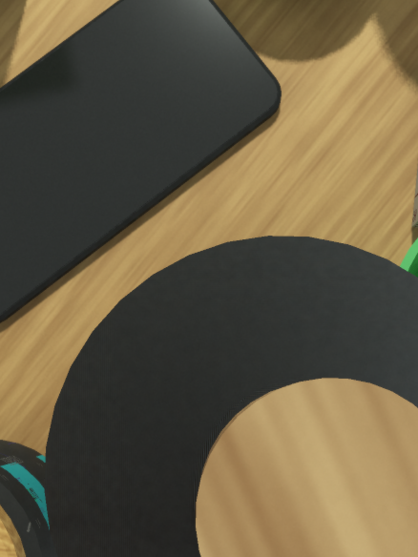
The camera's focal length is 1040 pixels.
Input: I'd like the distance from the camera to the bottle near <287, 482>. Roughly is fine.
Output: 11 centimeters.
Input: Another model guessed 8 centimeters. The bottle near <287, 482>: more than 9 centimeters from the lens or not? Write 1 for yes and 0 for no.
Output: 1
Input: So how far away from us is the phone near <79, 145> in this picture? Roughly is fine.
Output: 43 centimeters.
